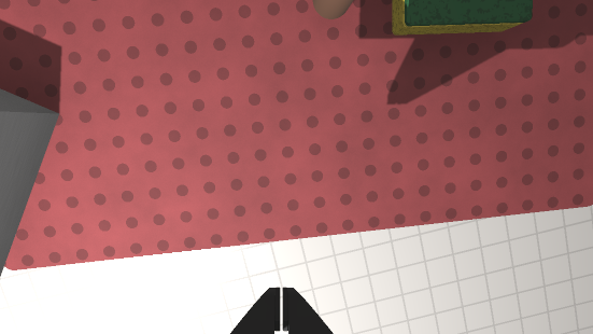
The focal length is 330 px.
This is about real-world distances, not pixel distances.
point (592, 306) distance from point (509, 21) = 282 mm
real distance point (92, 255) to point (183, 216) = 88 mm
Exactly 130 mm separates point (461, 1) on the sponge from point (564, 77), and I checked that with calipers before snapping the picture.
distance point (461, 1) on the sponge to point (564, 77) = 130 mm
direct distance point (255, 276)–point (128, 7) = 254 mm
